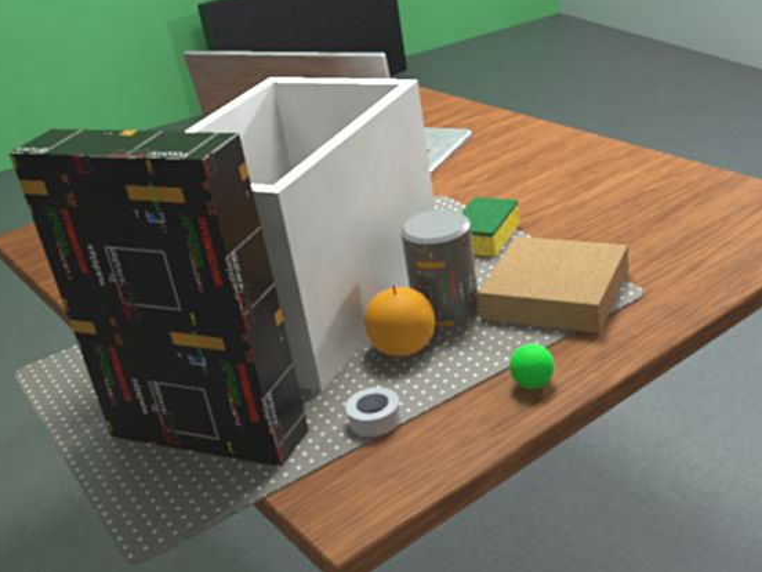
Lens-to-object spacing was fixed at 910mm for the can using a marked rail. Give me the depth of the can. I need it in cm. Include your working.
Depth = 91.0 cm (from the question)
So the depth is 91.0 cm.
